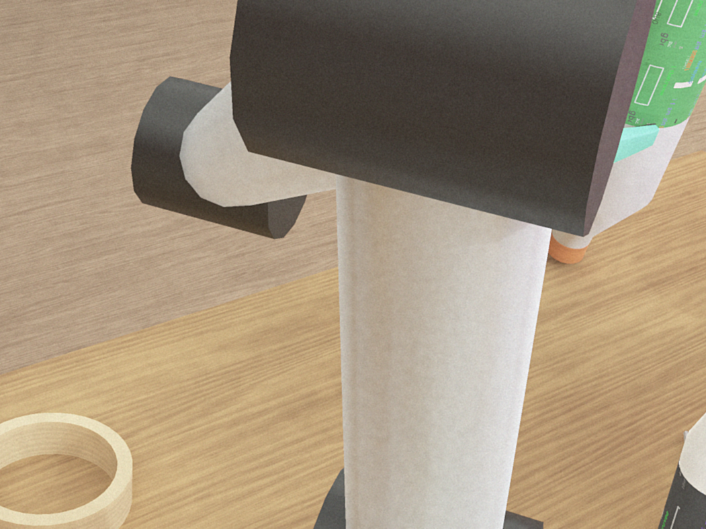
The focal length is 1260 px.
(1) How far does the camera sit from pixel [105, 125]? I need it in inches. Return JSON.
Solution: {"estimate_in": 100.8}
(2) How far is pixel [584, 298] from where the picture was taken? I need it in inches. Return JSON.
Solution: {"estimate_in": 36.9}
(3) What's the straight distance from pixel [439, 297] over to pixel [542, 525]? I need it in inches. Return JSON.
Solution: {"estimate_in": 8.5}
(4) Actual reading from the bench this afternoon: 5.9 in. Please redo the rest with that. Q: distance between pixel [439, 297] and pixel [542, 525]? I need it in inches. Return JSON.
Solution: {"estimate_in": 5.9}
